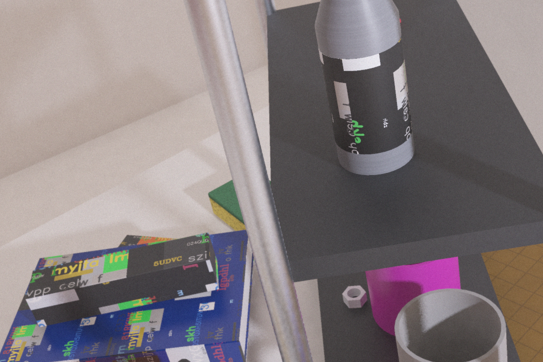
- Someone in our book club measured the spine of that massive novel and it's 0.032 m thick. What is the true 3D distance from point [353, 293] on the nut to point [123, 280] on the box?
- They're about 0.216 m apart.
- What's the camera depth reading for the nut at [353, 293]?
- 0.747 m from the camera.
